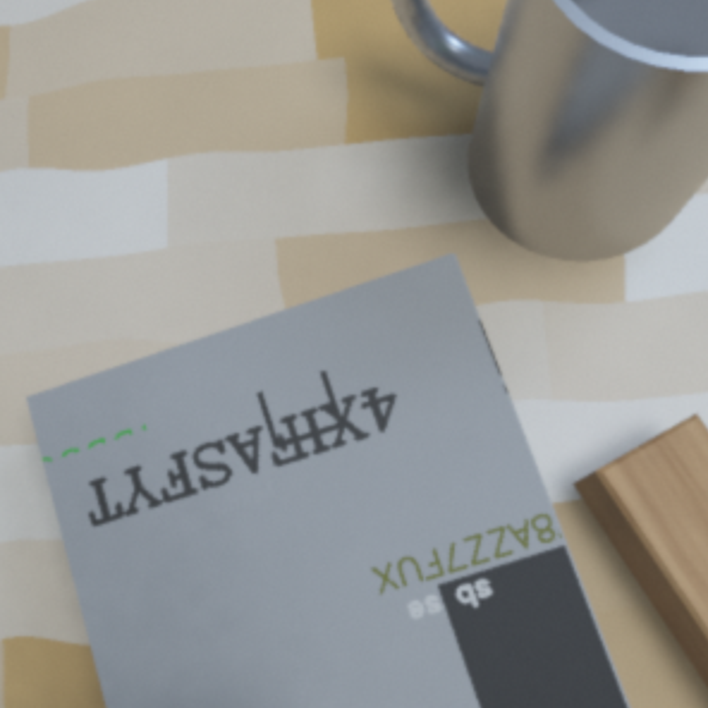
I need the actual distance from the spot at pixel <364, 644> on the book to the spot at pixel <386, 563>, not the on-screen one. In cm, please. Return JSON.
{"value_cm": 2.3}
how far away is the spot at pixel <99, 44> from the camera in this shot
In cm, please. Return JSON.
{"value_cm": 29.3}
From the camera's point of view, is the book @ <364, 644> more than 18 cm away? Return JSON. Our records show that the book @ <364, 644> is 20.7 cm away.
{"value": true}
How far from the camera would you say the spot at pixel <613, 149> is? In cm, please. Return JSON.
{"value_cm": 21}
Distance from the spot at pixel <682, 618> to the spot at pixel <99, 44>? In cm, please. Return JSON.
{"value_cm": 26.9}
